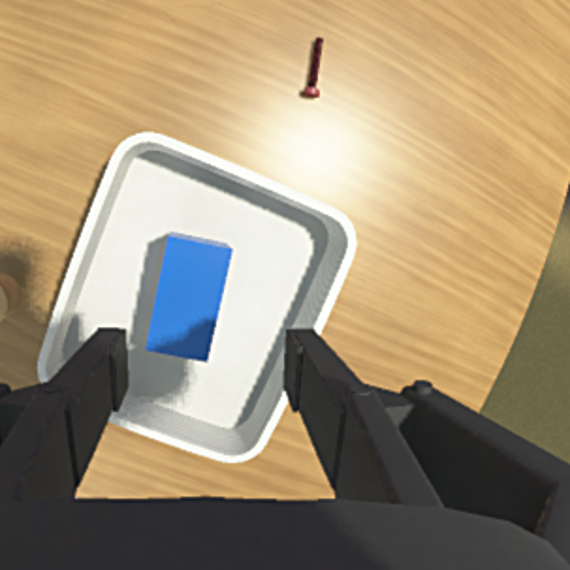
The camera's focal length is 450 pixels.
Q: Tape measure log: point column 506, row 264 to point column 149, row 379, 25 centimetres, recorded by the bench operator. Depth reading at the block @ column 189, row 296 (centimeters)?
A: 21.4
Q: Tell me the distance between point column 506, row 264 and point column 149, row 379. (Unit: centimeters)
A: 25
